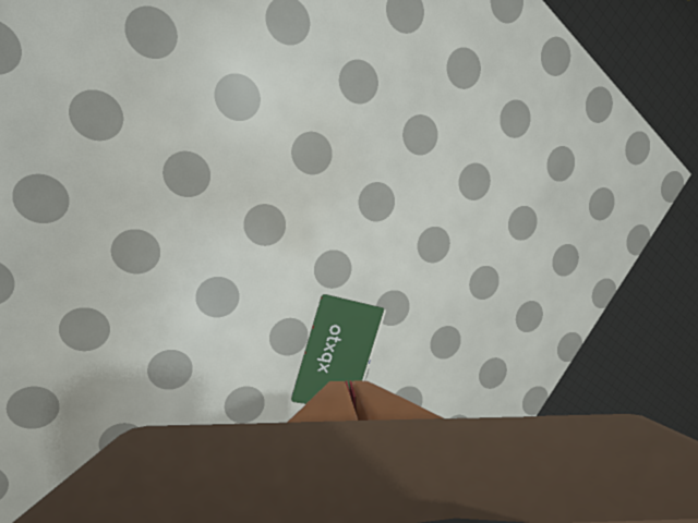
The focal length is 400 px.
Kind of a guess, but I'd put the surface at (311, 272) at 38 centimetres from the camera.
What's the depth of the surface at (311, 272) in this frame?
29 centimetres
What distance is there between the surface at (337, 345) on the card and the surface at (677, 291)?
179 centimetres
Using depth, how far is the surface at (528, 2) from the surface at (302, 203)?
23 centimetres
